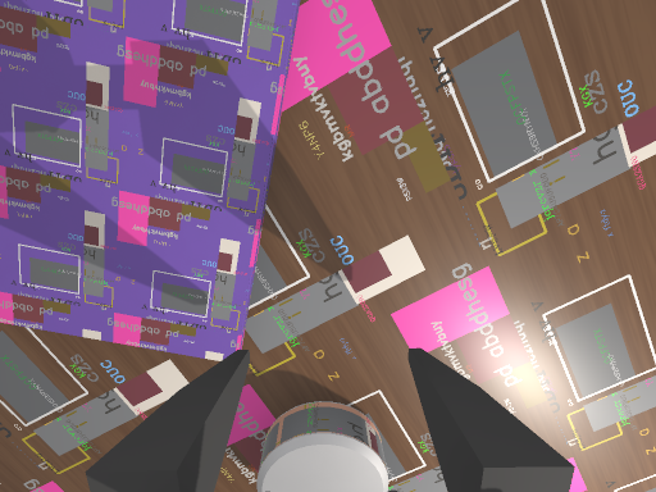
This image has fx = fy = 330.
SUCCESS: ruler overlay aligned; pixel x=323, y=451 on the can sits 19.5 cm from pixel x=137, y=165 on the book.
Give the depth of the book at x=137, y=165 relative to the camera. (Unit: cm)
17.6
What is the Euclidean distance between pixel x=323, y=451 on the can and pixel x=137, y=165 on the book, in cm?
19.5
